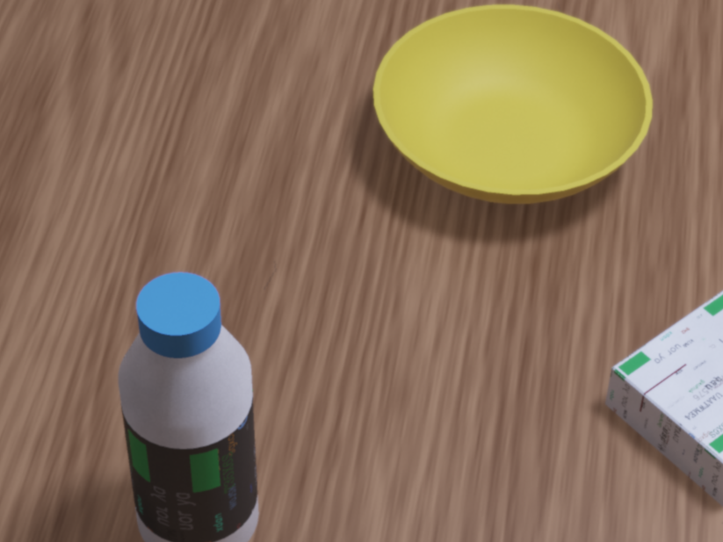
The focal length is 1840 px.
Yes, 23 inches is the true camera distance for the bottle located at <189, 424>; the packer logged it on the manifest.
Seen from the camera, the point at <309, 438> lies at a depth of 27 inches.
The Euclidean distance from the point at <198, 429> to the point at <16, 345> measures 6 inches.
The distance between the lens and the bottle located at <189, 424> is 23 inches.
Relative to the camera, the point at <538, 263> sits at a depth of 29 inches.
